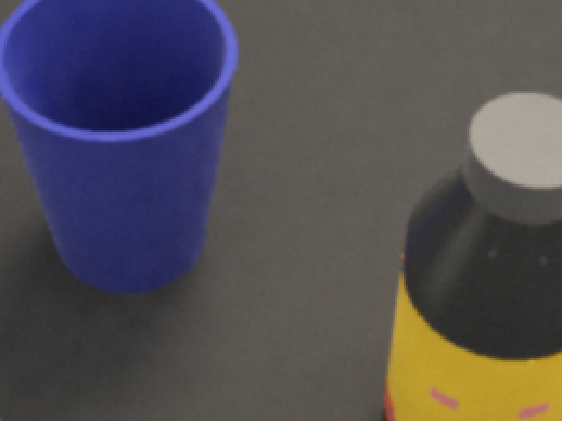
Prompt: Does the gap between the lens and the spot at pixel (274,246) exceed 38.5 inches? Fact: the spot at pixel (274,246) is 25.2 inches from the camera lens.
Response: no

